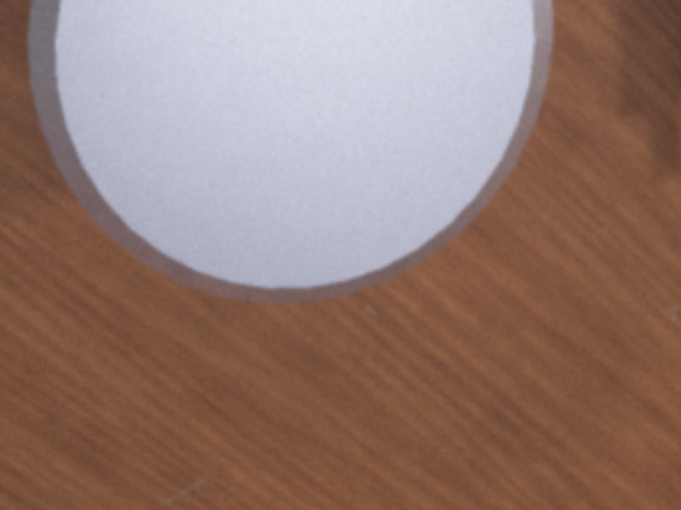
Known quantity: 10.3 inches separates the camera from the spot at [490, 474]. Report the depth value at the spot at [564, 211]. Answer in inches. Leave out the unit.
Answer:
9.6
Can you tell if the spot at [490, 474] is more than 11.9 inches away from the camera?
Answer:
no
